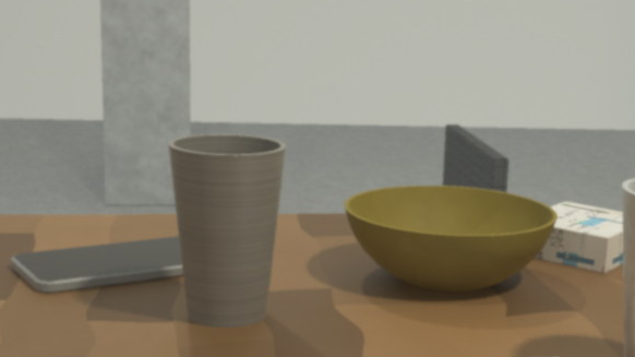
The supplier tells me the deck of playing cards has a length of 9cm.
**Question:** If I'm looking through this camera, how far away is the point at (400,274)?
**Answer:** roughly 76.2cm

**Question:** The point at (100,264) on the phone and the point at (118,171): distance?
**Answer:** roughly 290.3cm

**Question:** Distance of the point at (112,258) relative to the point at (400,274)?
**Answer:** roughly 20.3cm

